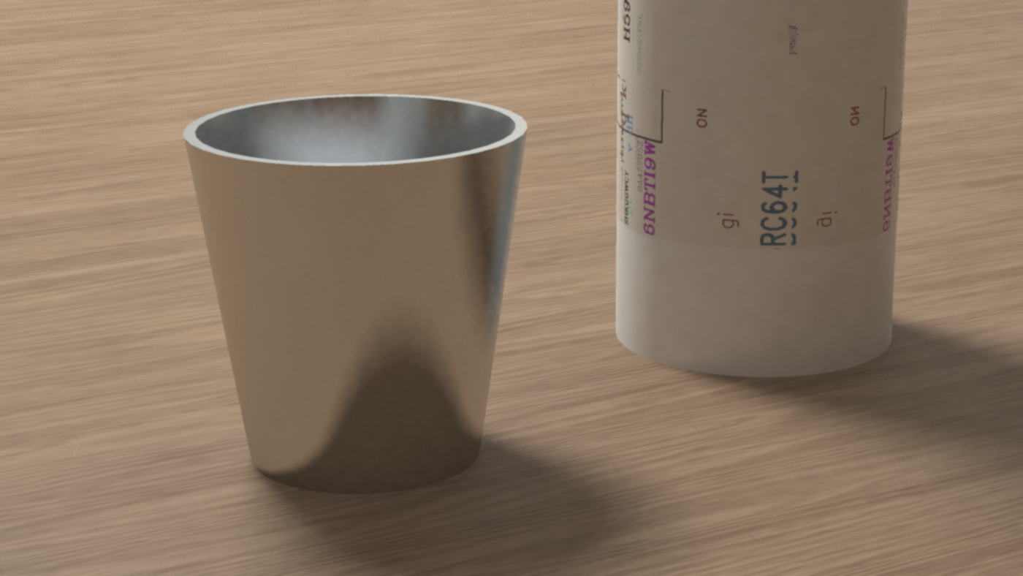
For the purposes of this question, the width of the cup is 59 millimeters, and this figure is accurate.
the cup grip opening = 59 millimeters
